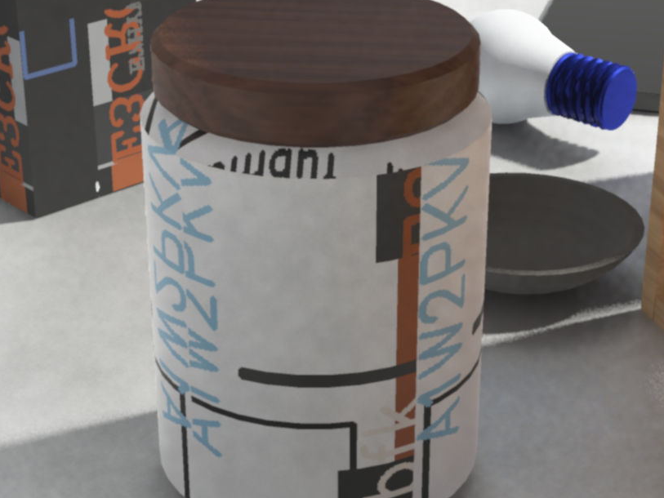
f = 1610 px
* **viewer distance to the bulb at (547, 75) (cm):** 61.4
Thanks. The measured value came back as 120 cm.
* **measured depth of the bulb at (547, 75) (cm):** 120
